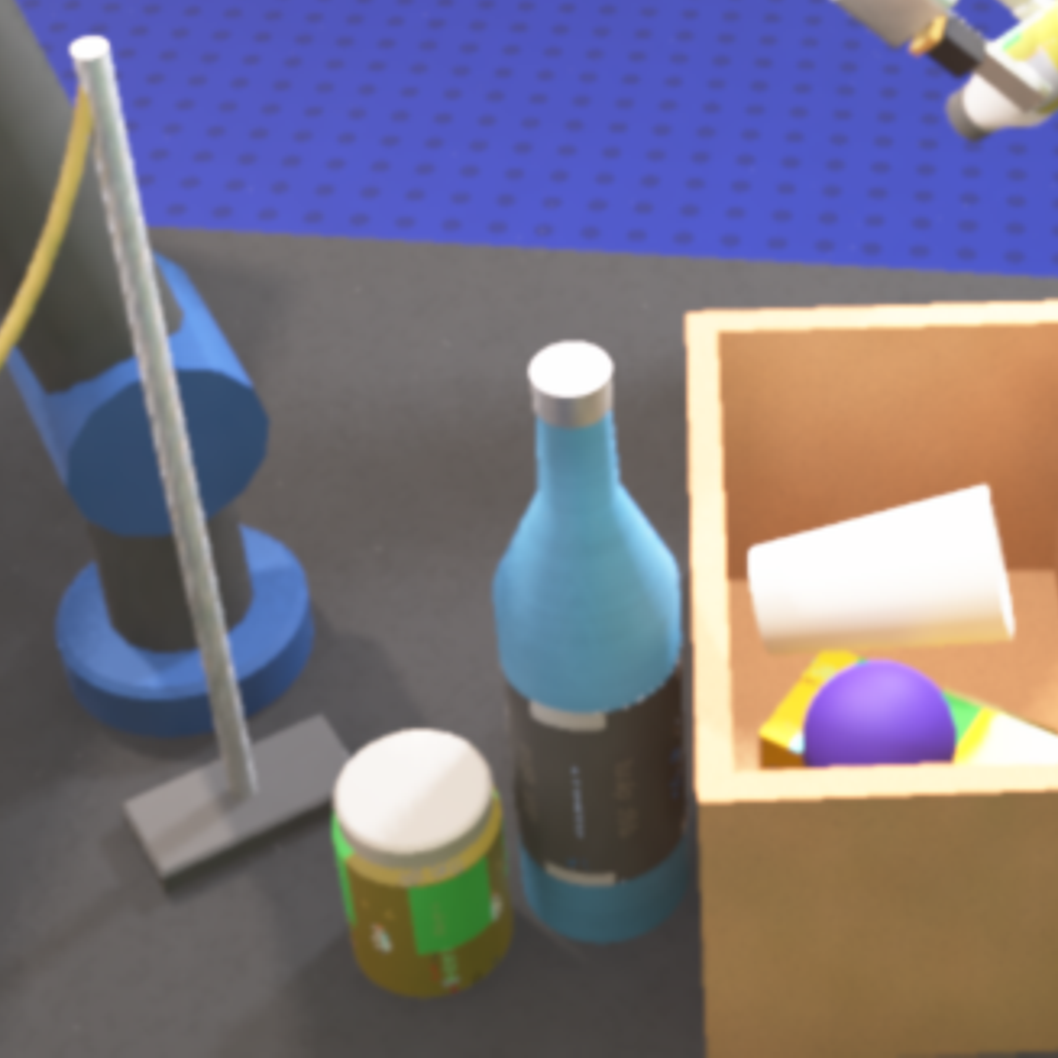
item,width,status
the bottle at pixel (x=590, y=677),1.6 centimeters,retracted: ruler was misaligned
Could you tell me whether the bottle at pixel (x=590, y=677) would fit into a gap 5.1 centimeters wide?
No

